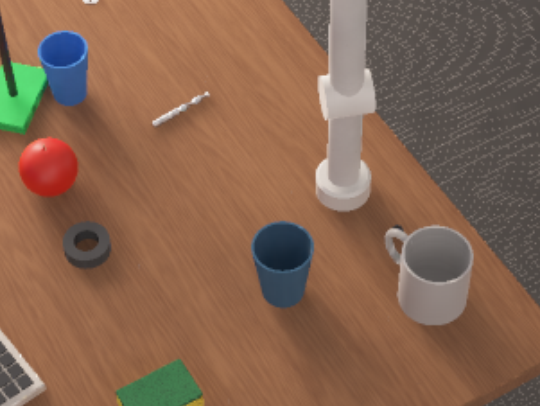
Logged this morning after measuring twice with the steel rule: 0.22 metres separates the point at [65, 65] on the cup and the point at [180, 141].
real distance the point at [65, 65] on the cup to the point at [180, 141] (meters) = 0.22
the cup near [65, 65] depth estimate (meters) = 2.42
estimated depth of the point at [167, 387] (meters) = 2.08
